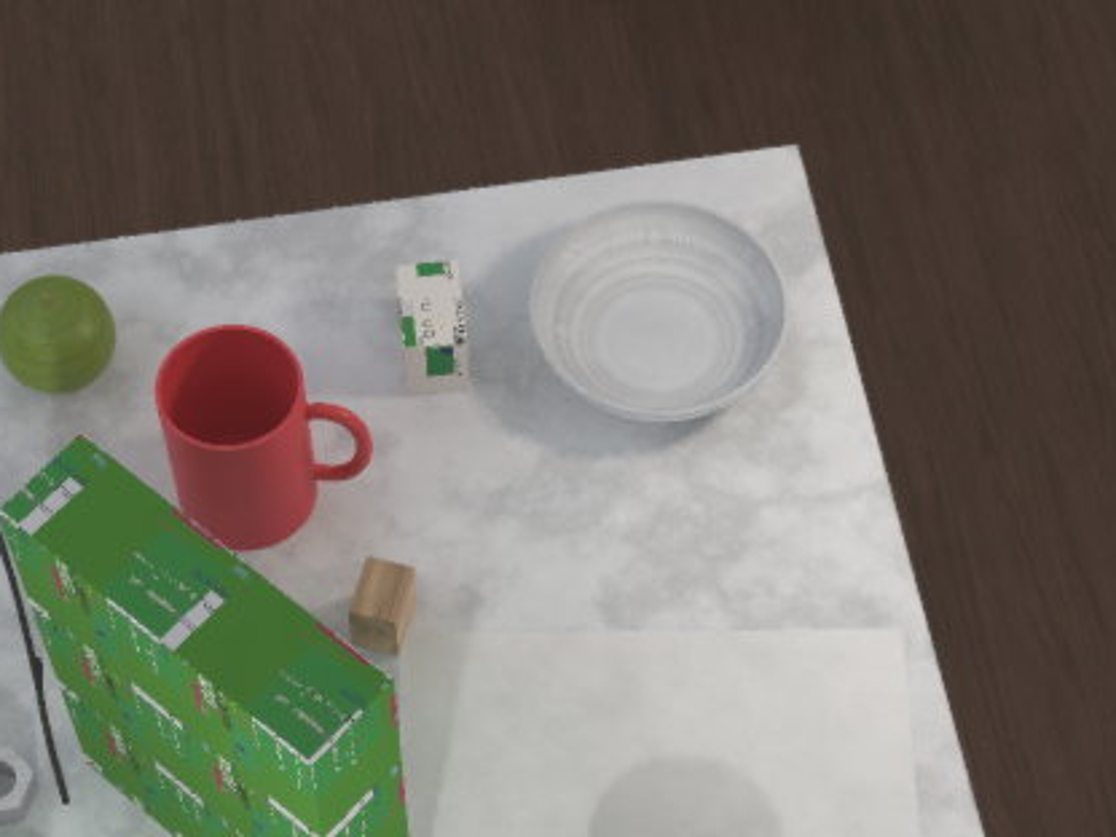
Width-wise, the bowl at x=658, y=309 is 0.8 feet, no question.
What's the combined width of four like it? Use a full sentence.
That comes to 3.2 feet.

